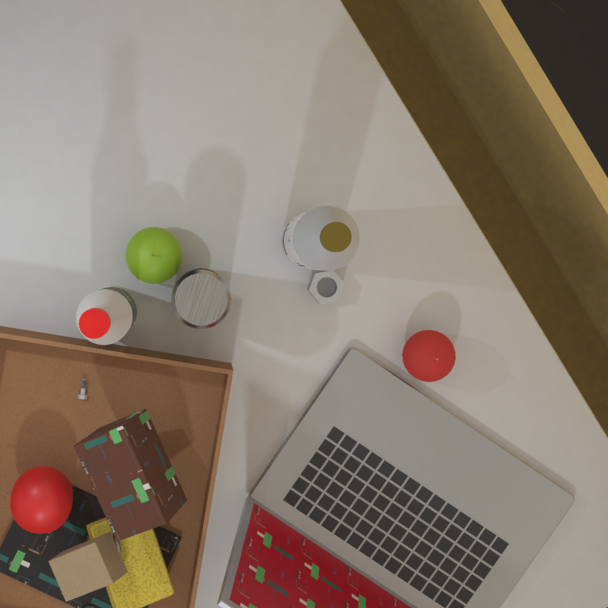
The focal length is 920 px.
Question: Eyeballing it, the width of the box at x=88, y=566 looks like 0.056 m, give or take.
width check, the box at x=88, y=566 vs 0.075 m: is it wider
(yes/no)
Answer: No.

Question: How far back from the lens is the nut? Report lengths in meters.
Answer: 1.121

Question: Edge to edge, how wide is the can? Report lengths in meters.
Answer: 0.065

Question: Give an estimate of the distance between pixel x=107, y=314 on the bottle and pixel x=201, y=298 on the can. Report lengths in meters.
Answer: 0.14

